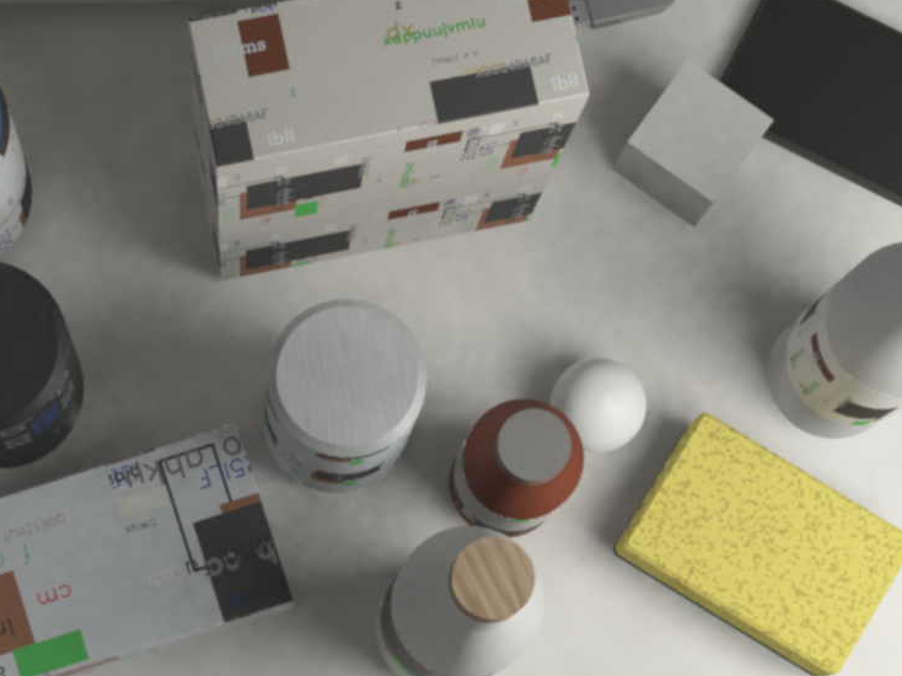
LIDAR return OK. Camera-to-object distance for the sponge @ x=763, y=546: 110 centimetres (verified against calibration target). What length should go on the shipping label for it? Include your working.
Depth ≈ 110.0 cm (as stated)
Edge pixels: (654, 480), (873, 613)
Apparent size = √((873 - 654)² + (613 - 480)²) = 256 px
Focal length ≈ 2450 px
Real size = depth × apparent size / focal length = 110.0 × 256 / 2450 = 11.5 cm
